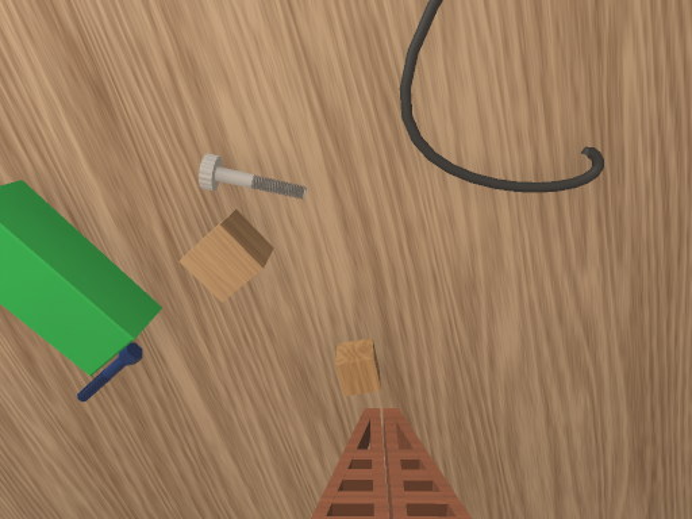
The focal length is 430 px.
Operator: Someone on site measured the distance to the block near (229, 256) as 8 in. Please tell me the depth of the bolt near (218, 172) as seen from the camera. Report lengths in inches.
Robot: 8.1
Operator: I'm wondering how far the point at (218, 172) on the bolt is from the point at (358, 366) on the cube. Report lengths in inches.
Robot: 4.9
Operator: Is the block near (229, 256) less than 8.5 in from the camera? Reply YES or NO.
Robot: YES.
